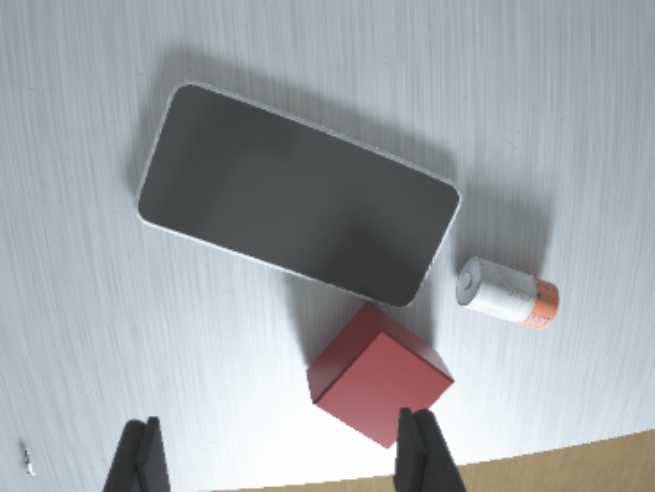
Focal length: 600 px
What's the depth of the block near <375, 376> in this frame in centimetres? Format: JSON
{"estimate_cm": 28.3}
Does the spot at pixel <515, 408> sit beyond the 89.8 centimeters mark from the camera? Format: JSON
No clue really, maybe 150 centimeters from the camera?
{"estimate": false}
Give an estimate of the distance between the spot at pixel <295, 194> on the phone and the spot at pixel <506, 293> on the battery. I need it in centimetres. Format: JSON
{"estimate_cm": 11.5}
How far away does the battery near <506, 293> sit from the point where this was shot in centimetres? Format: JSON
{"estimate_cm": 28.8}
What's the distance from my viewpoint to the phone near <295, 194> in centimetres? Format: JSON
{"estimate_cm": 27.6}
